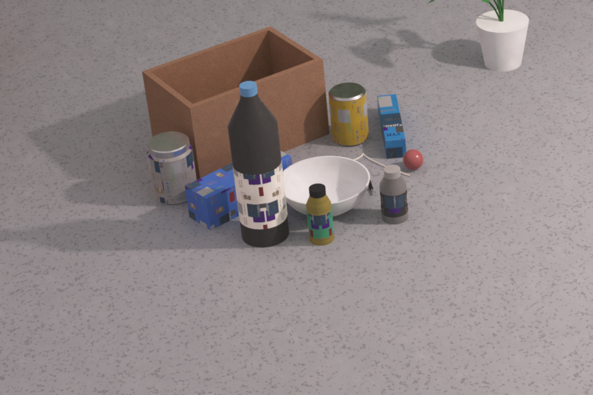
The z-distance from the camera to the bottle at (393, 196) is 2.75 m.
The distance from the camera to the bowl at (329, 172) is 2.9 m.
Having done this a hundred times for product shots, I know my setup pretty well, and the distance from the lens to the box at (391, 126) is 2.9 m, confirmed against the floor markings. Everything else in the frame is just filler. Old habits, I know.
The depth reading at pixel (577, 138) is 2.88 m.
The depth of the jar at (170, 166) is 2.76 m.
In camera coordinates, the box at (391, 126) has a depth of 2.9 m.
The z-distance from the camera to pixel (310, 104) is 2.92 m.
